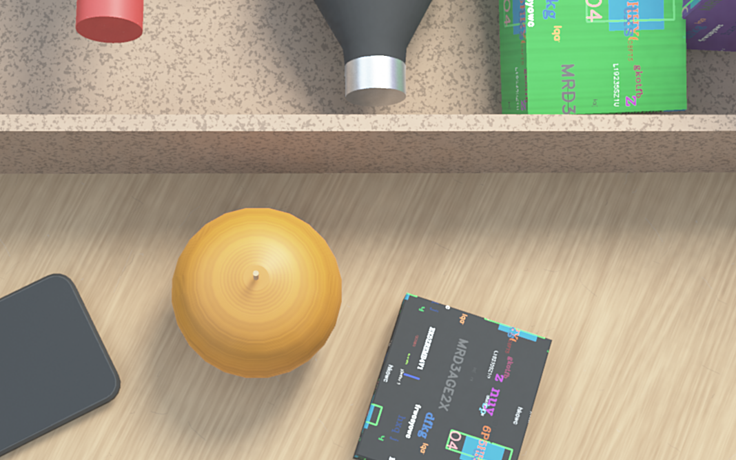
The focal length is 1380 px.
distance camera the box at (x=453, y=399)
The box at (x=453, y=399) is at a depth of 667mm.
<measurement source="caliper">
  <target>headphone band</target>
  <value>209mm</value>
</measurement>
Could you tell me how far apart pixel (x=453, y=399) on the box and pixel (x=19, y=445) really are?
Taking depth into account, pixel (x=453, y=399) on the box and pixel (x=19, y=445) are 212mm apart.
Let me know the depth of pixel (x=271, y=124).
The depth of pixel (x=271, y=124) is 642mm.
